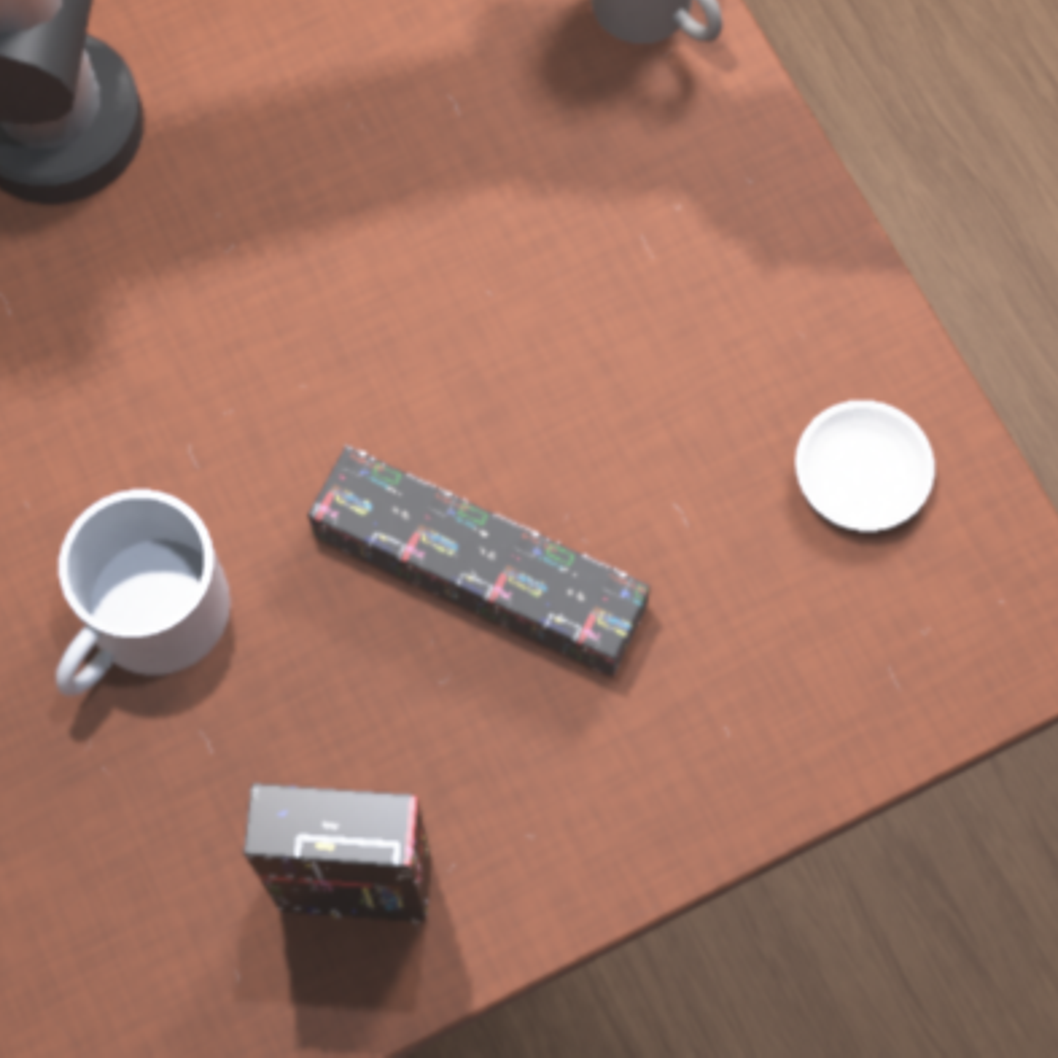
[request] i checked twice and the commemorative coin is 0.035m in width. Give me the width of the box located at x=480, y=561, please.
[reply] 0.05m.
